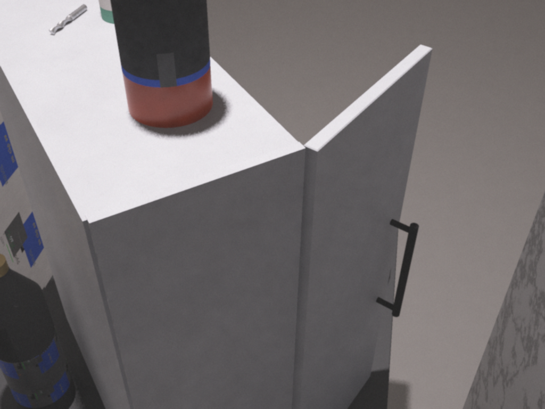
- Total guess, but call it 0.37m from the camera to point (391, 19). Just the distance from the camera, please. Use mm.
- The camera is 3982 millimeters from point (391, 19).
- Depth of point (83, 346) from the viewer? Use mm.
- Roughly 969 millimeters.
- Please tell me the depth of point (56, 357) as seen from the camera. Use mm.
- Close to 938 millimeters.
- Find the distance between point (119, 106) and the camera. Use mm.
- Looks like 578 millimeters.
